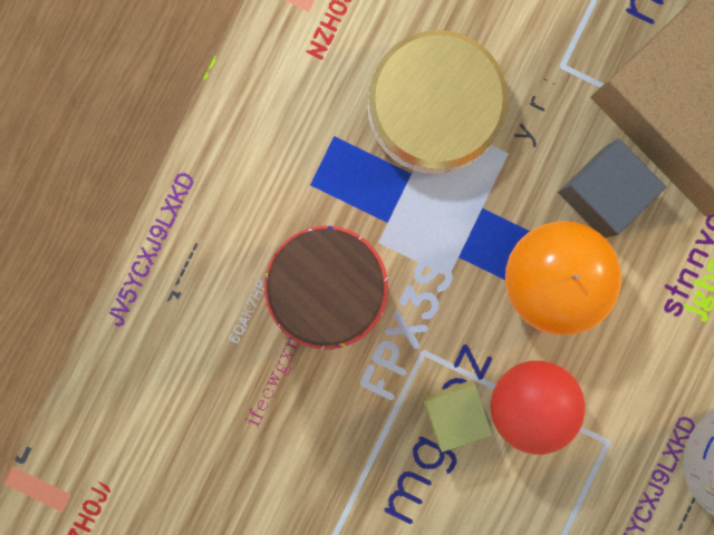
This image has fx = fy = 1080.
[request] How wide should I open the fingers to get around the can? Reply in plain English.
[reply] Width-wise, the can comes in at 3.4 inches.
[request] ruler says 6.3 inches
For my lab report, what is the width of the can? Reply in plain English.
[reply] For the can, the width is 6.3 inches.
